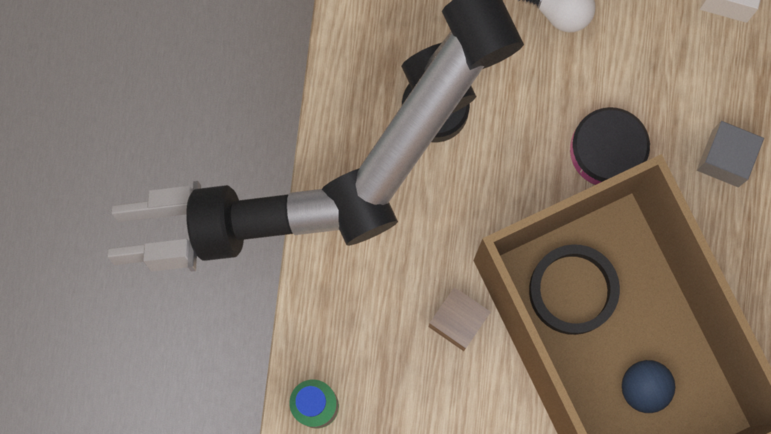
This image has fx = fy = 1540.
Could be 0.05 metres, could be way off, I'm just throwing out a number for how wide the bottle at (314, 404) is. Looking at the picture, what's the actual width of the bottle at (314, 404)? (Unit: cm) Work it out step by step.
Distance from the camera ≈ 157.3 cm
Endpoints: (296, 386), (331, 422)
Size in pixels = sqrt((331 - 296)^2 + (422 - 386)^2) = 50 px
Real size = distance from the camera * size in pixels / focal length = 157.3 * 50 / 1540 = 5.1 cm
